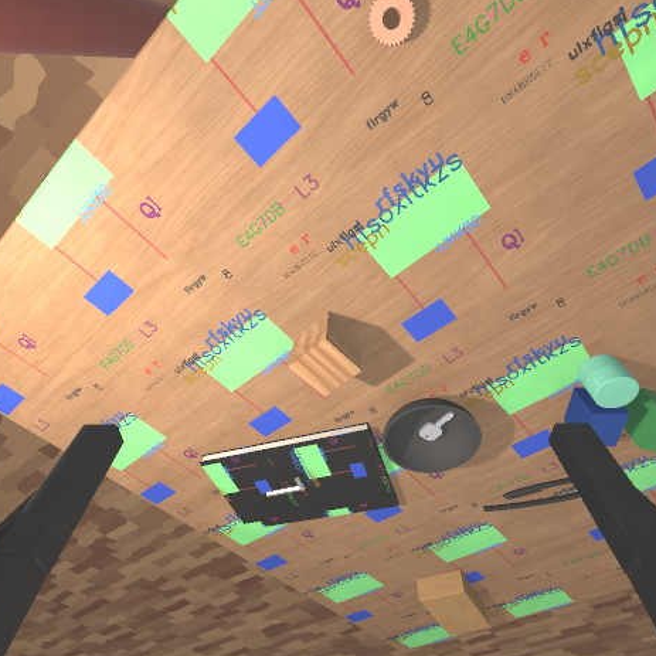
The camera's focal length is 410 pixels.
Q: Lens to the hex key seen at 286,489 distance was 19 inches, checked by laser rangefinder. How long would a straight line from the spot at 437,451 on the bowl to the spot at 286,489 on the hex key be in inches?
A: 7.1 inches
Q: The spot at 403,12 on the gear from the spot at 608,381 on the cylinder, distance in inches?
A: 12.8 inches
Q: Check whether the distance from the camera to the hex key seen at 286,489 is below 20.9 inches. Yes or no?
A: yes
